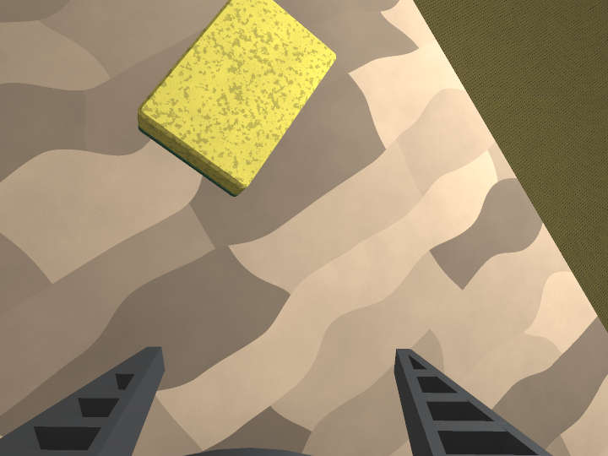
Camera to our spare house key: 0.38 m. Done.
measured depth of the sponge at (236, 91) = 0.252 m.
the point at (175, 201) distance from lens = 0.262 m.
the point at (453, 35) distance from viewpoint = 1.582 m.
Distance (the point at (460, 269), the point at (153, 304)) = 0.221 m.
